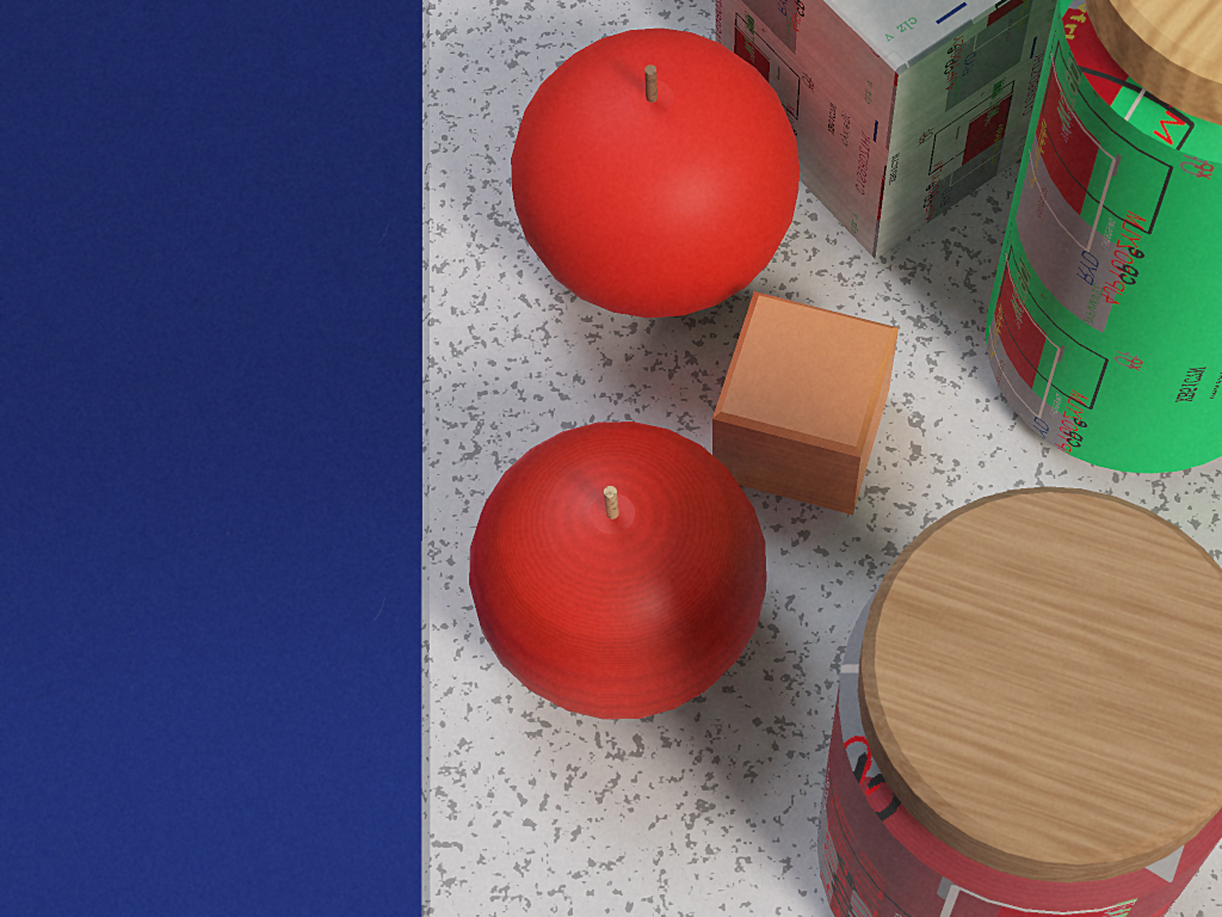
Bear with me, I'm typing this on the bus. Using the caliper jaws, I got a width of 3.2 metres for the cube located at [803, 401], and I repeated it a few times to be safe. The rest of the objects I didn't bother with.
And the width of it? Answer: That 3.2 metres doesn't fit this picture. I'd estimate 0.034 metres.
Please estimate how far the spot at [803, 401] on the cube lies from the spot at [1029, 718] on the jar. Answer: 0.132 metres
